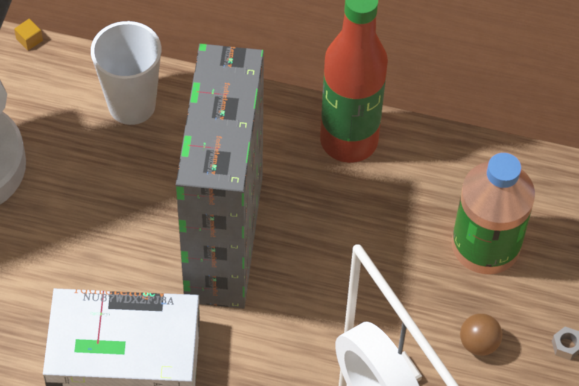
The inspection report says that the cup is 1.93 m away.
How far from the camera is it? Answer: Using the given value, 1.93 m.
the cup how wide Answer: 0.07 m
